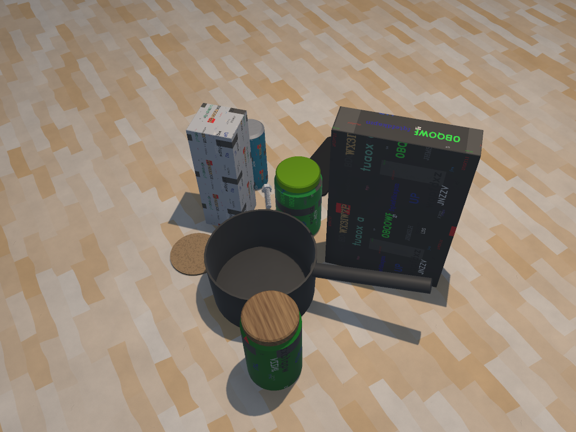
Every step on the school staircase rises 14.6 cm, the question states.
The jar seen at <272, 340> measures 7.6 cm across.
